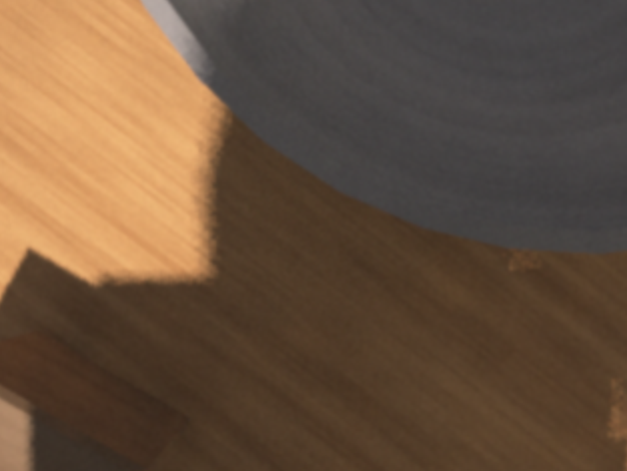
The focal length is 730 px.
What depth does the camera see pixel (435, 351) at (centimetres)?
Close to 14.1 centimeters.
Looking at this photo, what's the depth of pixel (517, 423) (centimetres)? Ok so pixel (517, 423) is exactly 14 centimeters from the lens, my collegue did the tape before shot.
14 centimeters from the camera.
